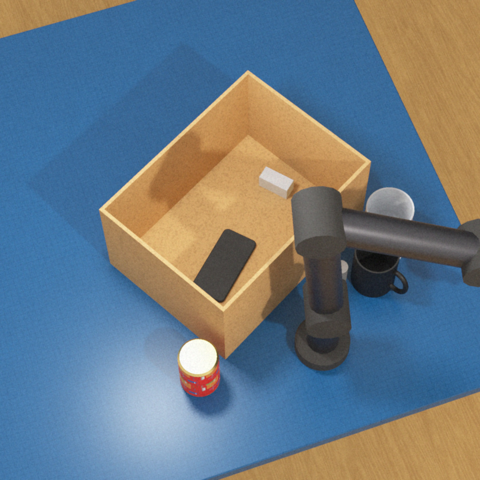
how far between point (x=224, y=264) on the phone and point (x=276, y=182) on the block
Looks like 0.2 m.
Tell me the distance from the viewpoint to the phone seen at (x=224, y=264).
Roughly 2.53 m.
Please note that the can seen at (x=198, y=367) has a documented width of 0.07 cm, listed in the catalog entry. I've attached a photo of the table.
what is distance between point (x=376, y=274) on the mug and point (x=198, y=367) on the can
approx 0.37 m
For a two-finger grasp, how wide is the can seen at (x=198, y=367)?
Roughly 0.07 m. The 0.07 cm figure must have the wrong number or unit.
